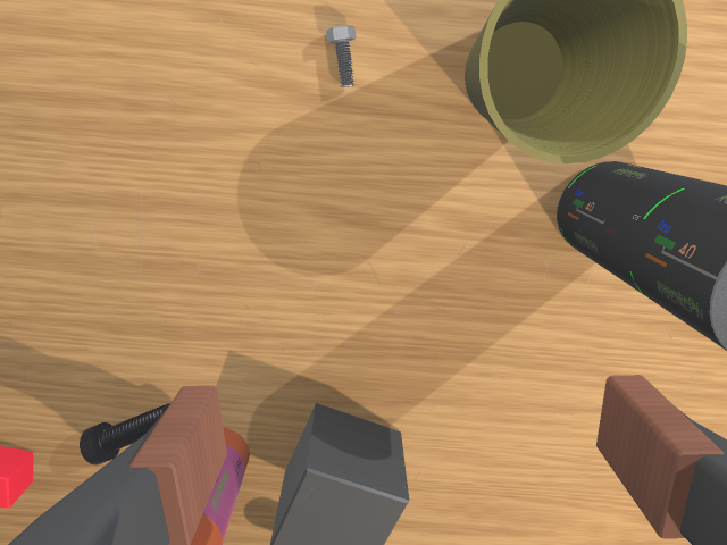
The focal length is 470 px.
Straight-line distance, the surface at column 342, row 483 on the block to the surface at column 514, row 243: 16.7 cm.
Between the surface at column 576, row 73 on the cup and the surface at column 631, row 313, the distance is 15.2 cm.
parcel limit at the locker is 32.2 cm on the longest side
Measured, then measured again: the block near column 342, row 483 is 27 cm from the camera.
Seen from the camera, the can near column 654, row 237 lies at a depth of 18.8 cm.
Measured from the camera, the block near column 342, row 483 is 27 cm away.
